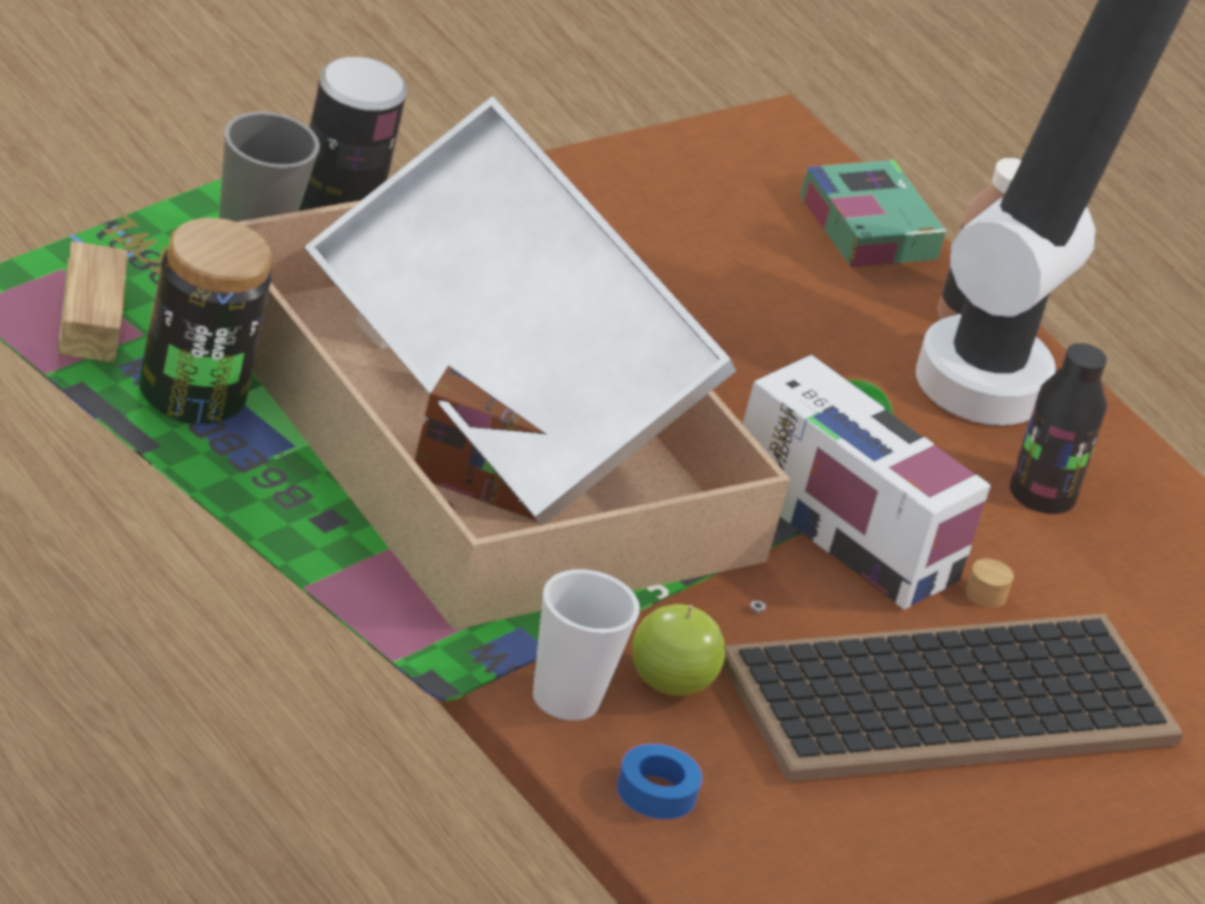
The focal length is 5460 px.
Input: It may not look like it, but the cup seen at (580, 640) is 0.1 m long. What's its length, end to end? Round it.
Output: 0.1 m.
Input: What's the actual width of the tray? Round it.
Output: Around 0.2 m.
